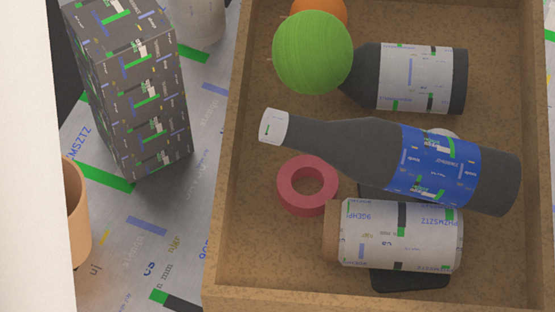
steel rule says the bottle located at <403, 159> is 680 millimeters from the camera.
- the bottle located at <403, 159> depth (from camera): 680 millimeters
